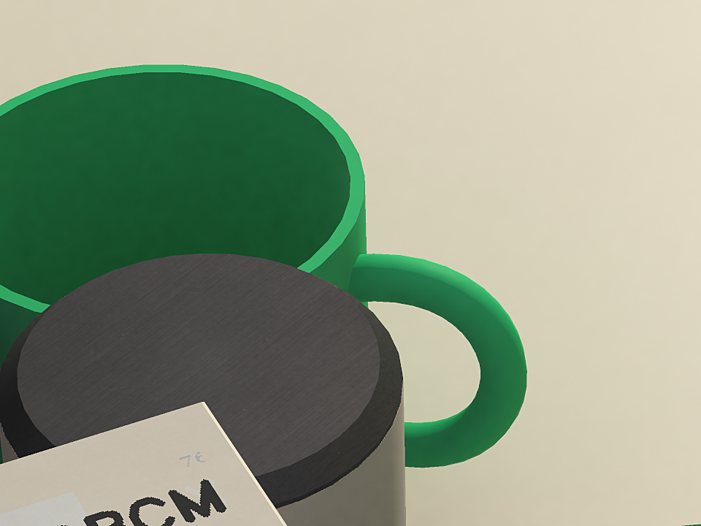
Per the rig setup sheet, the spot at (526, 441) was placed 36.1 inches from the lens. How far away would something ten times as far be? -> It works out to 361 inches.
